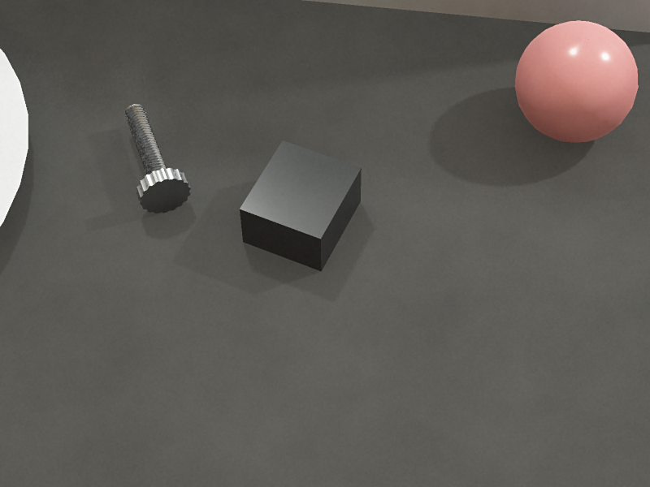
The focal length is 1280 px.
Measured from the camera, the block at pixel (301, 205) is 56.3 cm away.
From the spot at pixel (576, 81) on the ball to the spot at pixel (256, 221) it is 15.6 cm.
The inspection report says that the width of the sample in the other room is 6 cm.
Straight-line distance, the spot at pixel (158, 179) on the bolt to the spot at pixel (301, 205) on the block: 6.6 cm.
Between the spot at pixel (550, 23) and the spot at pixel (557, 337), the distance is 19.1 cm.
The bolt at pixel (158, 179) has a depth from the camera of 57.4 cm.
